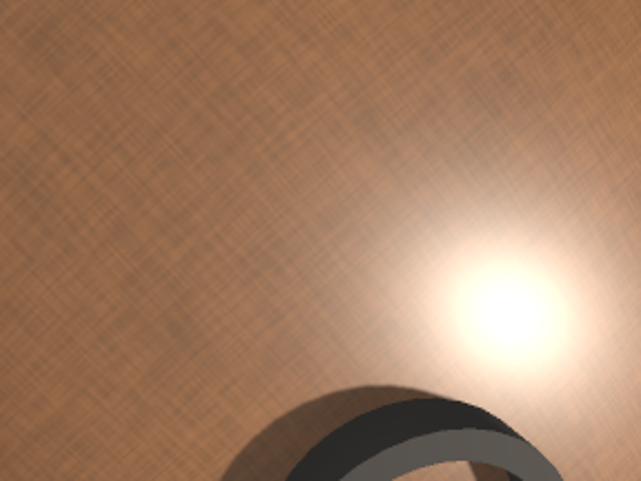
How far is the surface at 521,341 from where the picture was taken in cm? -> 20.3 centimeters
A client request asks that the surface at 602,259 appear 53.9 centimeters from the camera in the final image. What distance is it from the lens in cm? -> 20.7 centimeters
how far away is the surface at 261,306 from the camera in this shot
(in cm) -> 18.3 centimeters
